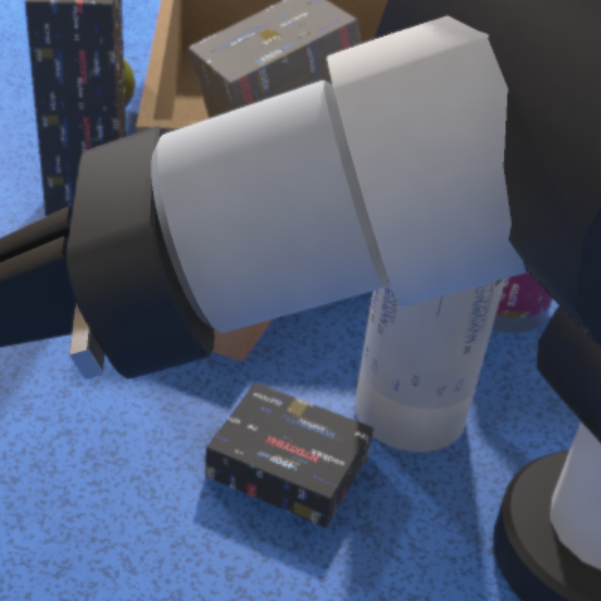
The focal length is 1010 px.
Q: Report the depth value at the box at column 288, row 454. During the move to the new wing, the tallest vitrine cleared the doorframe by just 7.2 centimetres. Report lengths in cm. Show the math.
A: Physical size ~ 8.8 cm
Opposite edges: (224, 424), (353, 479)
Size in pixels = sqrt((353 - 224)**2 + (479 - 424)**2) = 140 px
Depth = focal length * physical size / size in pixels = 1010 * 8.8 / 140 = 63.5 cm
